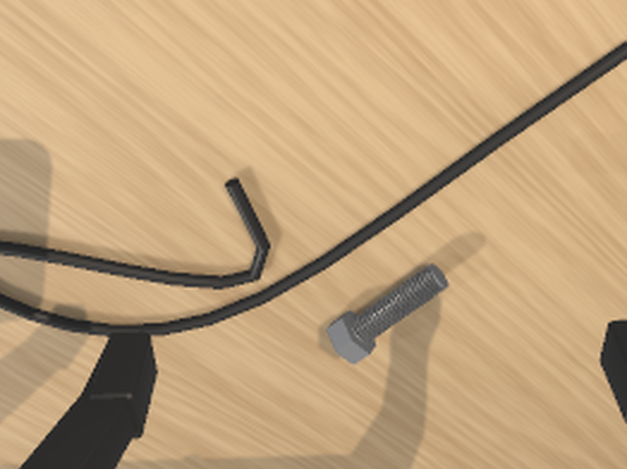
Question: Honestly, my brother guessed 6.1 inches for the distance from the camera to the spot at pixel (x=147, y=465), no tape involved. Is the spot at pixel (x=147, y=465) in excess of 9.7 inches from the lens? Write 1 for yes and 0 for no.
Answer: 1

